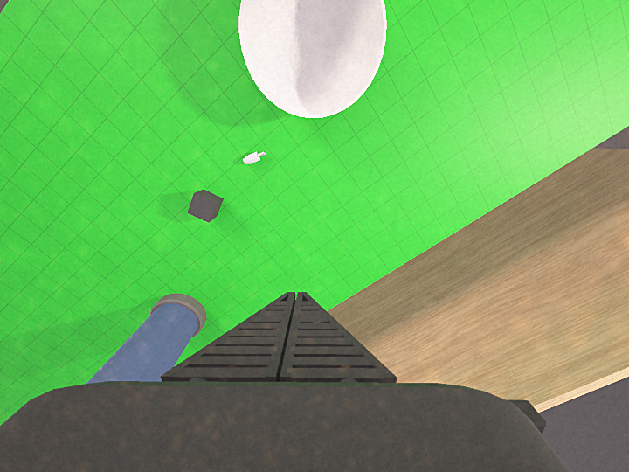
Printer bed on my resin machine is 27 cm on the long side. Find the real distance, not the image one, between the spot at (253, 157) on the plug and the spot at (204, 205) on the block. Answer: About 9.4 cm.
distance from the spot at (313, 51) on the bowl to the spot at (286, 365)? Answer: Just about 33.4 cm.
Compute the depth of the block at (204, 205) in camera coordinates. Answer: It's roughly 31.7 cm from the lens.
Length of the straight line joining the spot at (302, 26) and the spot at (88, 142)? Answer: approx 31.9 cm
